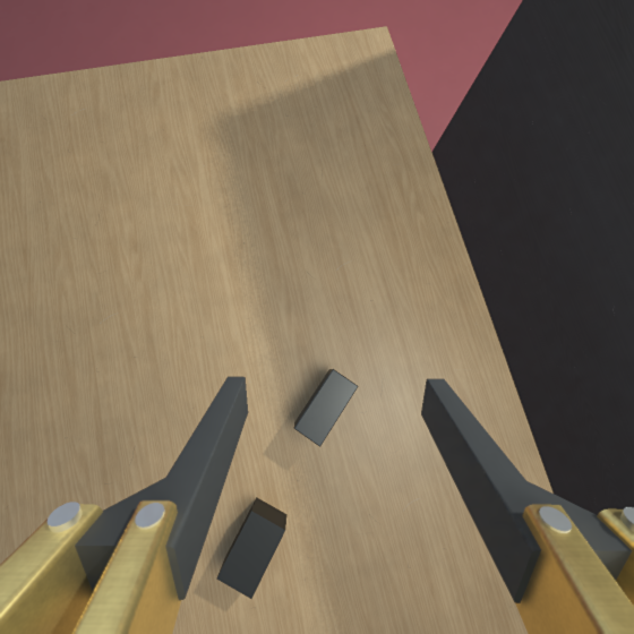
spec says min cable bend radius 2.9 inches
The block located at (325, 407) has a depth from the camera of 14 inches.
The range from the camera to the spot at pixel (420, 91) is 48 inches.
